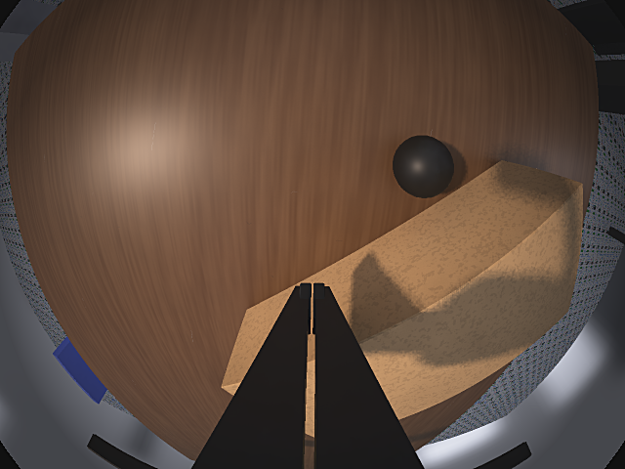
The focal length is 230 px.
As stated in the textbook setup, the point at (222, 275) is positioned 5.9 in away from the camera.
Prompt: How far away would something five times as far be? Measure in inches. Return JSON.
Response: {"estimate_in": 29.5}

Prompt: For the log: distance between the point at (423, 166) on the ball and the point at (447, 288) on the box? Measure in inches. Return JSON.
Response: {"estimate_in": 2.1}

